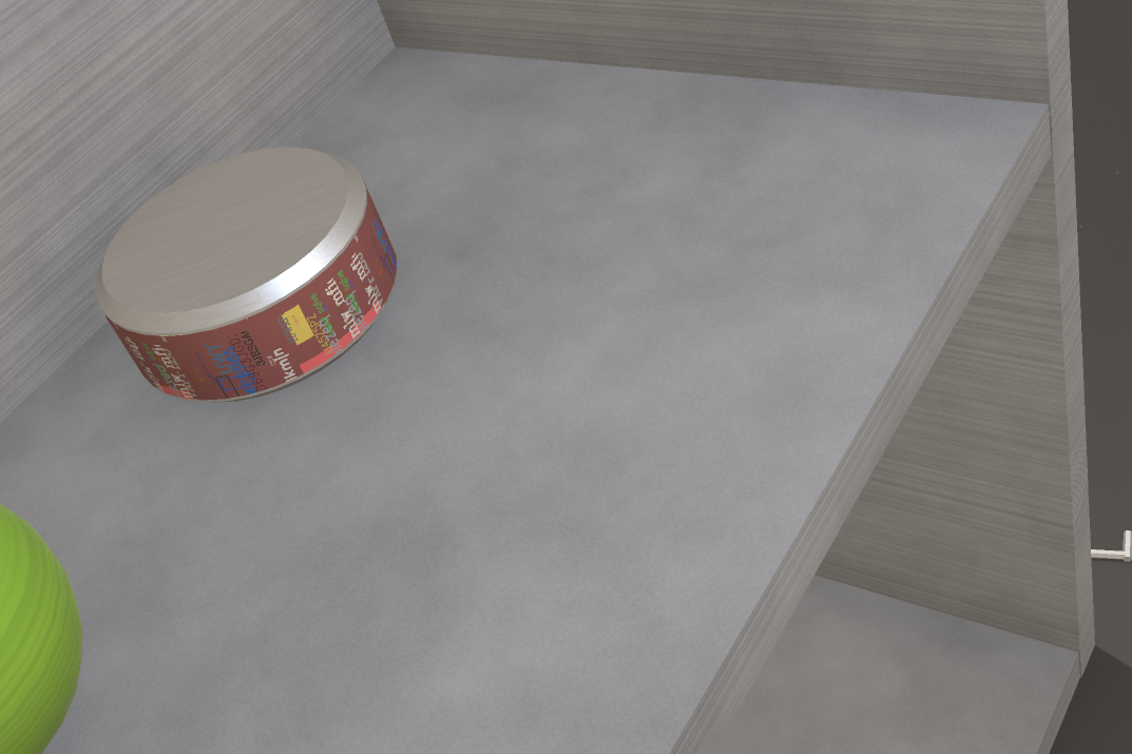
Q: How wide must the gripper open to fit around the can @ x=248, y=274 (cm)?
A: 8.1
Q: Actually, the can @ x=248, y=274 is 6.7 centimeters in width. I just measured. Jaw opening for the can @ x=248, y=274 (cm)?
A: 6.7
